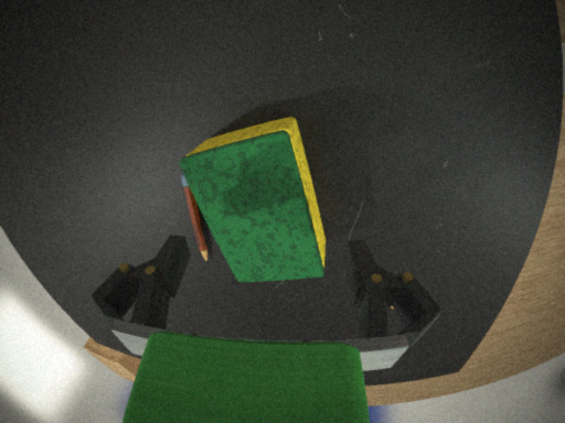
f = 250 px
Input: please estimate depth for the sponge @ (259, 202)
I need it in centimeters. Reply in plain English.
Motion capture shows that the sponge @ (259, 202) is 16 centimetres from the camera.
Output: 16 centimeters from the camera.
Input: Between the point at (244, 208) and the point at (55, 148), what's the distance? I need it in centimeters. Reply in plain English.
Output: 27 centimeters
